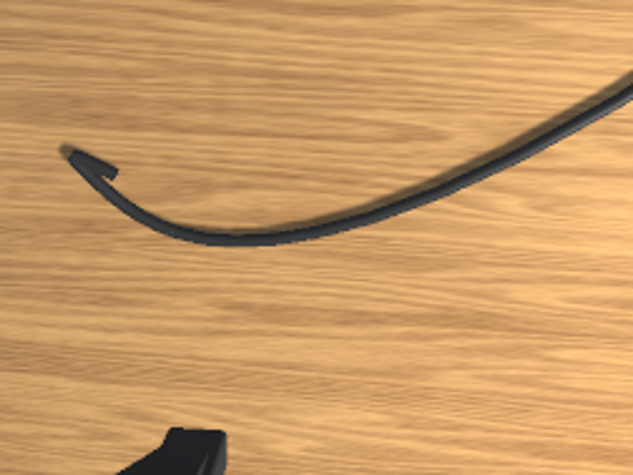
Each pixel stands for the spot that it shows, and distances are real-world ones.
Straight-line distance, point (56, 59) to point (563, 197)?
228mm.
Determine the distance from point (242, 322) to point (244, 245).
43mm.
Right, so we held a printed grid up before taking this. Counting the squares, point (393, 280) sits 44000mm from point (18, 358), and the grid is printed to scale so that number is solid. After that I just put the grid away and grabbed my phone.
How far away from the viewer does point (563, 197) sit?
403mm.
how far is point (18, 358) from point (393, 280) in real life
44000mm can't be right. It looks like about 189mm.
